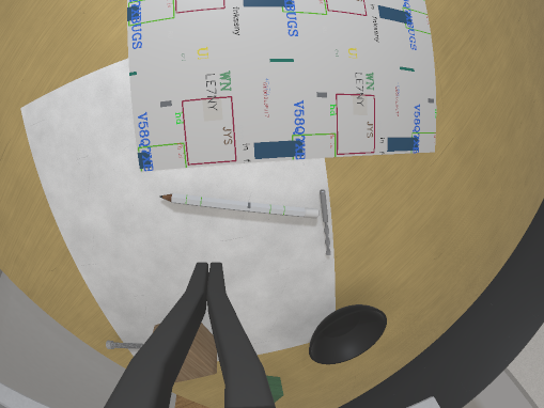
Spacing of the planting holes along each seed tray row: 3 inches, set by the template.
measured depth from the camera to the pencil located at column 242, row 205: 8 inches.
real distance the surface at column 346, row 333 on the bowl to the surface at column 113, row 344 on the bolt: 12 inches.
